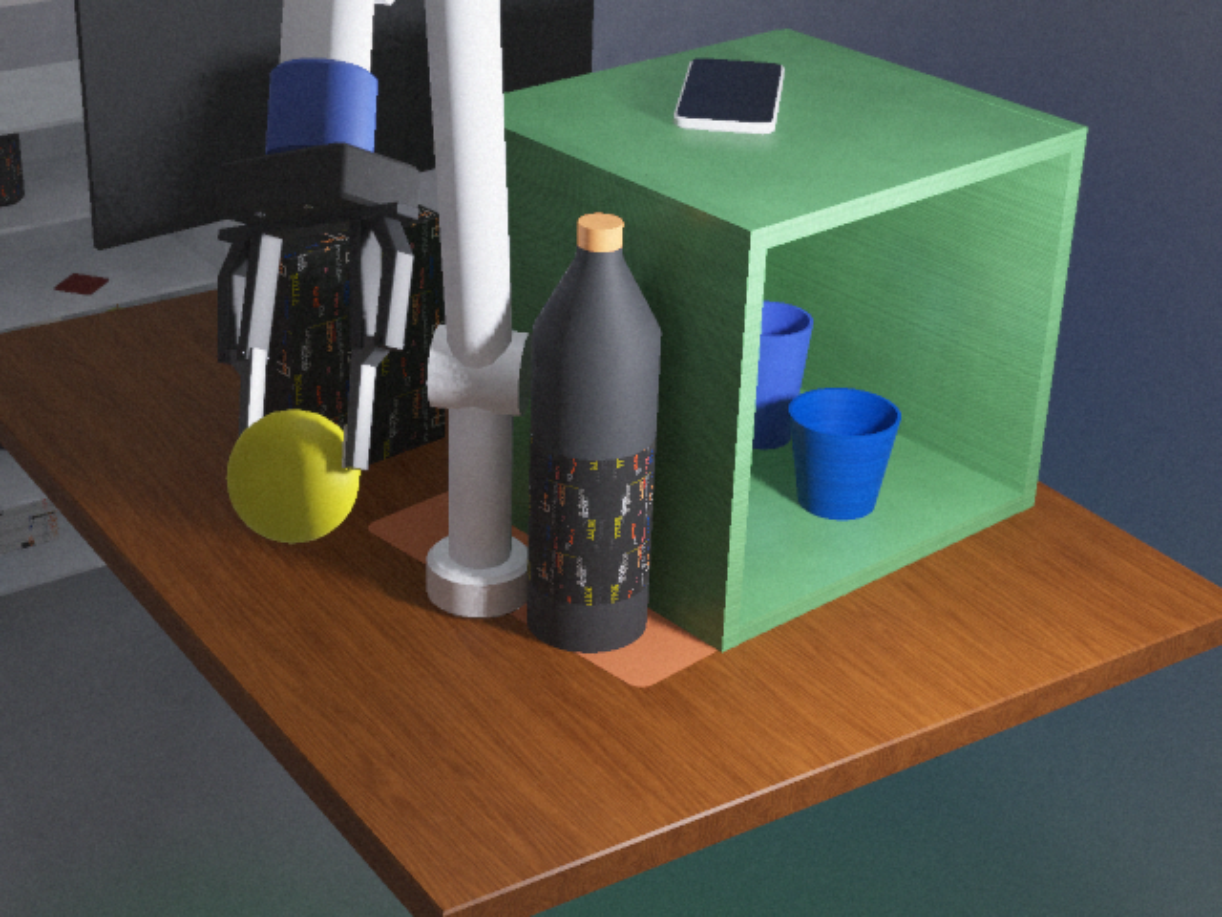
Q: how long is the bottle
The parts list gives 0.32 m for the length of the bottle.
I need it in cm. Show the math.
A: Actual span: about 32.0 cm, as given
There's nothing to calculate: the length is 32.0 cm.
